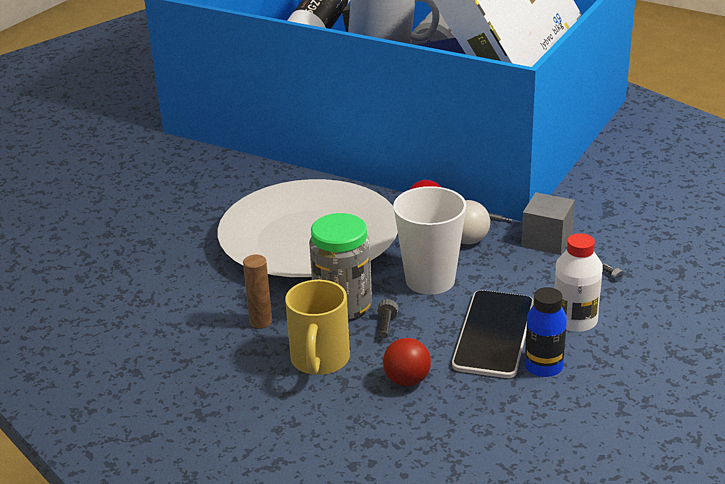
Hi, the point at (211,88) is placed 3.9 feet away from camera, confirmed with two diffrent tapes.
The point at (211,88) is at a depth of 3.9 feet.
